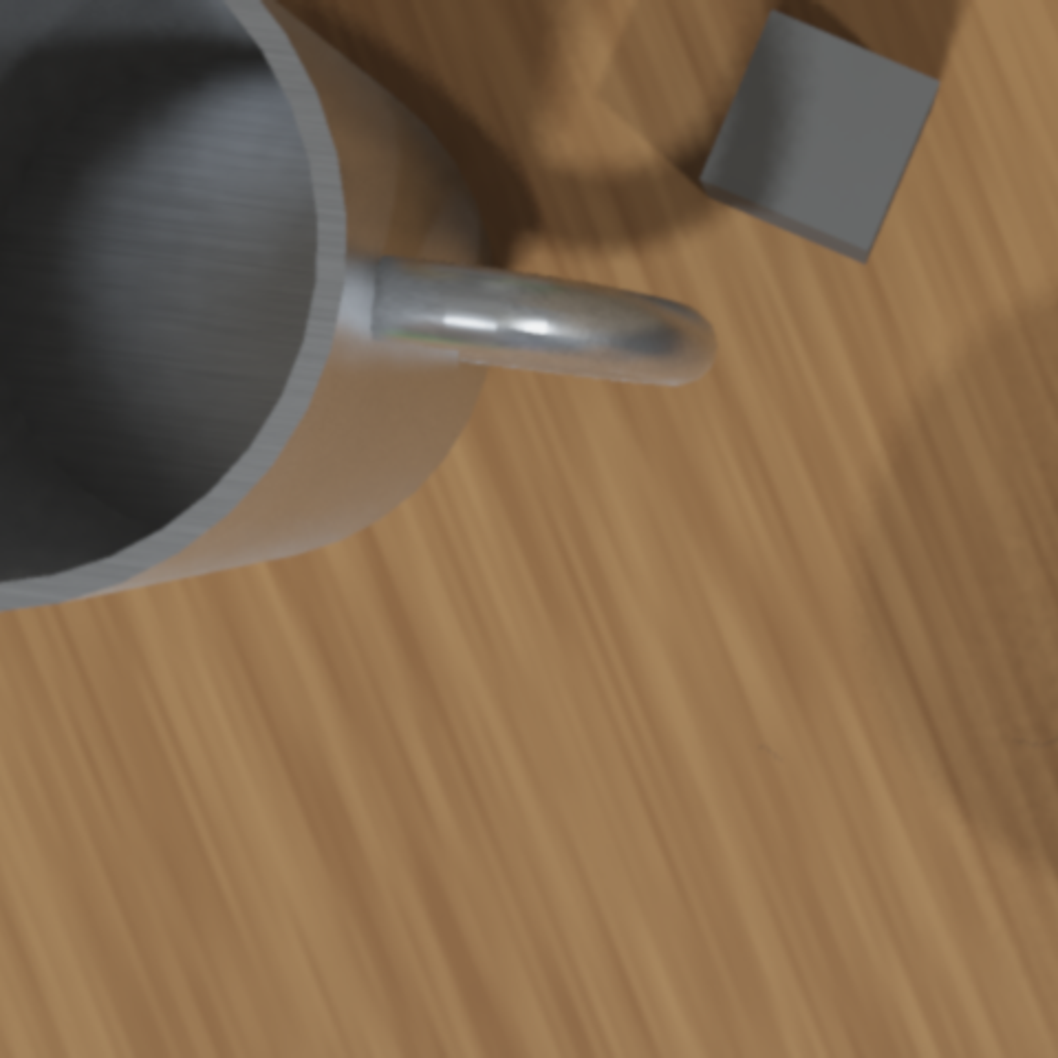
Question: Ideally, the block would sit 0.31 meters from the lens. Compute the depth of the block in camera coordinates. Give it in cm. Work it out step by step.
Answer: Actual size: about 2.6 cm
Edge pixels: (734, 101), (903, 173)
Apparent size = sqrt((903 - 734)^2 + (173 - 101)^2) = 184 px
Focal length: about 2390 px
Distance from the camera = focal length * actual size / apparent size = 2390 * 2.6 / 184 = 33.8 cm
